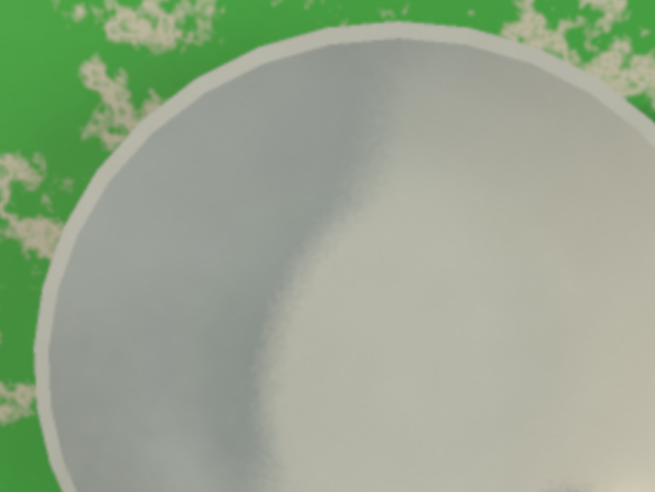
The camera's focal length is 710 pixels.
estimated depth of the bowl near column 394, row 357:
0.178 metres
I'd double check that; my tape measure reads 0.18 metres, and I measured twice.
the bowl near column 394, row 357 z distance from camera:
0.18 metres
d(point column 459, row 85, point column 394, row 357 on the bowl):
0.07 metres
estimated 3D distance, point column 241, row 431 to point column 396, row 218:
0.069 metres
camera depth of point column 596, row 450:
0.174 metres
